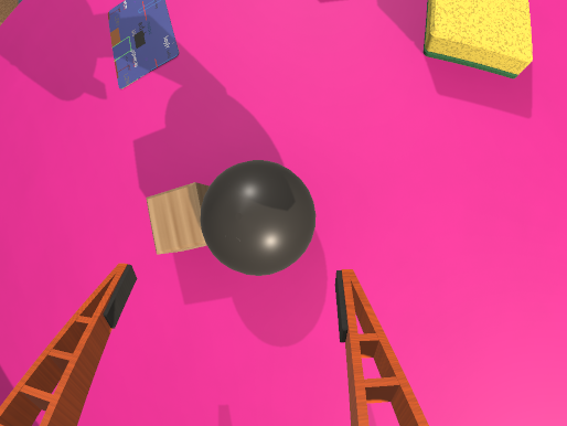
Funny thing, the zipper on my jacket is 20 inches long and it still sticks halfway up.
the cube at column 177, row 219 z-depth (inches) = 6.9
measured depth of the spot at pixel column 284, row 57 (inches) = 7.9
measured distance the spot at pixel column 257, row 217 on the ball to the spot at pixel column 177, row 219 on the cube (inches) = 2.2
